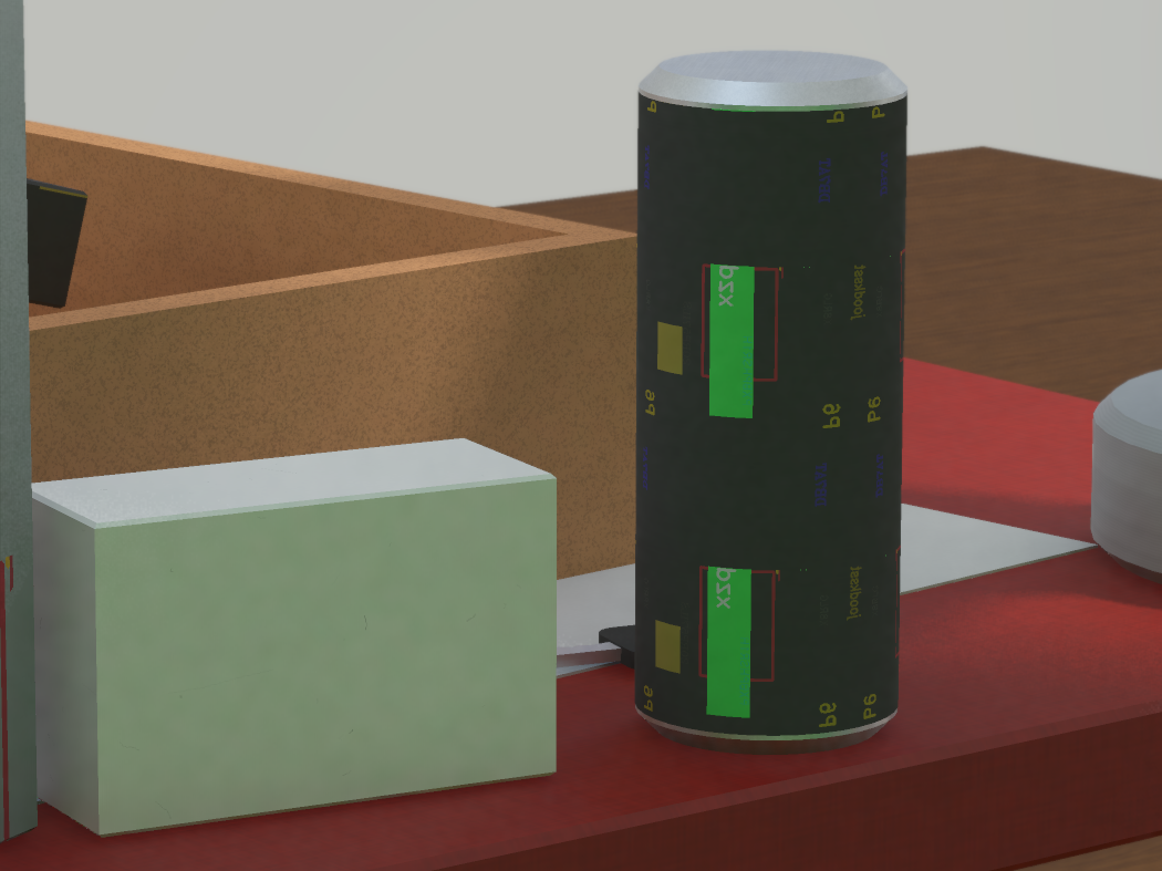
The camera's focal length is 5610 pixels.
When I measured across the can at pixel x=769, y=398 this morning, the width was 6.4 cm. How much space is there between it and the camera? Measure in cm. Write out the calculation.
Actual size = 6.4 cm (from the question)
Edge pixels: (637, 401), (902, 403)
Size in the image = sqrt((902 - 637)^2 + (403 - 401)^2) = 265 px
Depth = focal length * actual size / size in the image = 5610 * 6.4 / 265 = 135.5 cm
